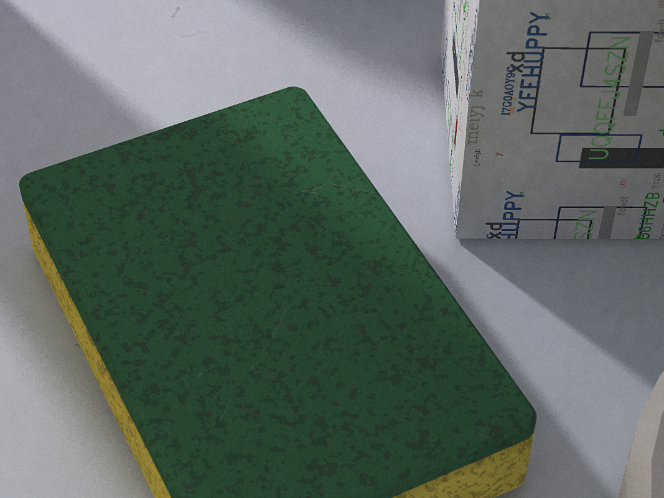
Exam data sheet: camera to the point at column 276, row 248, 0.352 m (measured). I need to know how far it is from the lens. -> 0.352 m
